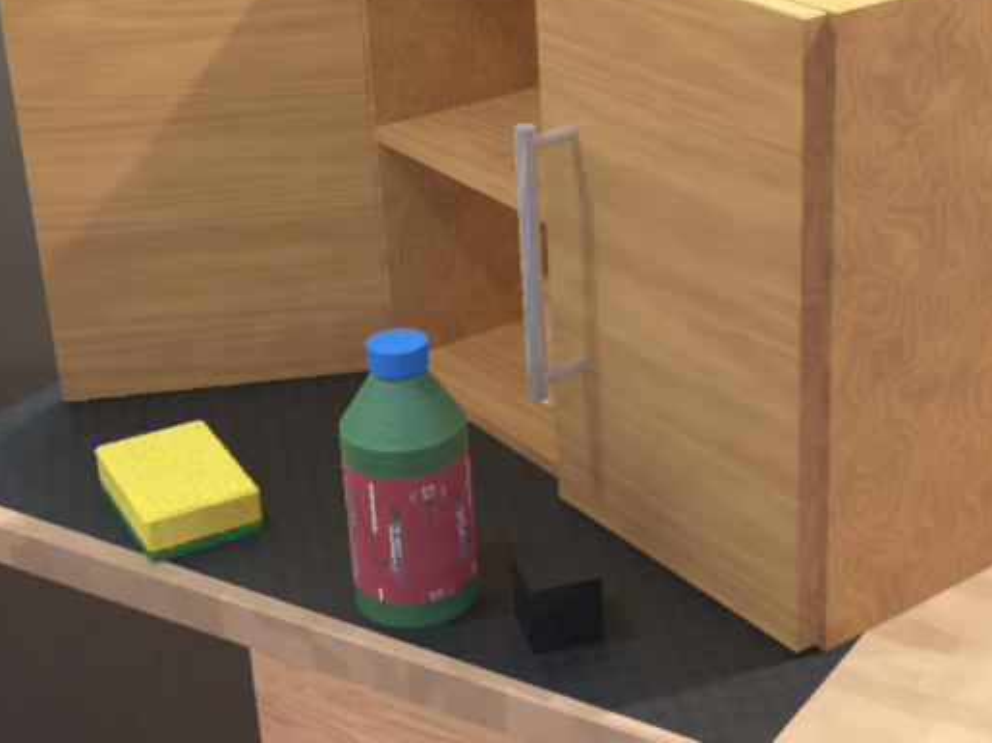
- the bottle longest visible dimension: 155 millimetres
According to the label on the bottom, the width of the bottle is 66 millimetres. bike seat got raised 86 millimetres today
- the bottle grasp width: 66 millimetres
